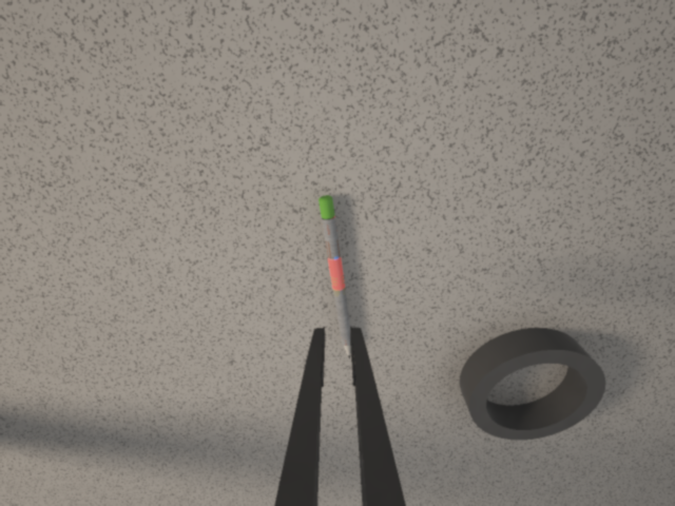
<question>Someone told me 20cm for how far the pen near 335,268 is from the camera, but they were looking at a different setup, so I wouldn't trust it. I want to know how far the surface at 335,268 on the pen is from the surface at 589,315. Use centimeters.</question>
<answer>about 20cm</answer>
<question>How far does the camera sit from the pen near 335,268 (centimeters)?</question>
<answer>about 22cm</answer>
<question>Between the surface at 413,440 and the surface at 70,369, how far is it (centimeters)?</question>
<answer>about 31cm</answer>
